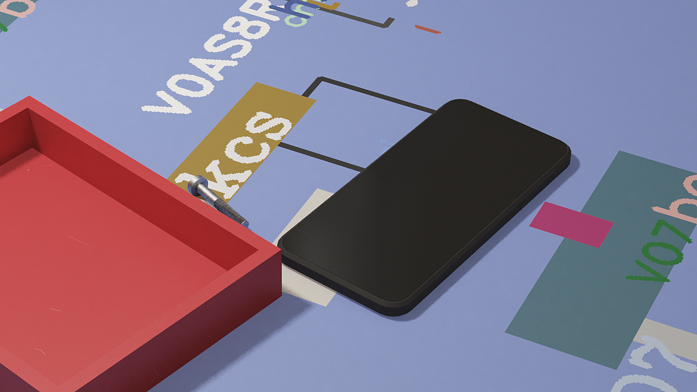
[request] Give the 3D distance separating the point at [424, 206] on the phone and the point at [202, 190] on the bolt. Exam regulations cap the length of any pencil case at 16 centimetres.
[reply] About 10 centimetres
